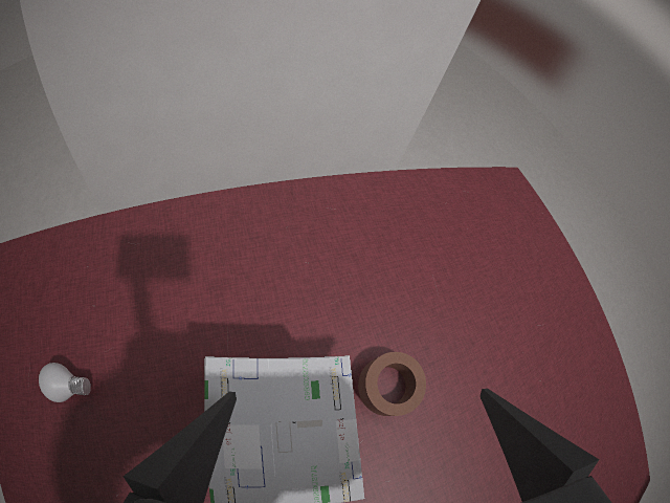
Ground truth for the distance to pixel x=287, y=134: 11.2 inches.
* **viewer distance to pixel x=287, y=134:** 11.2 inches.
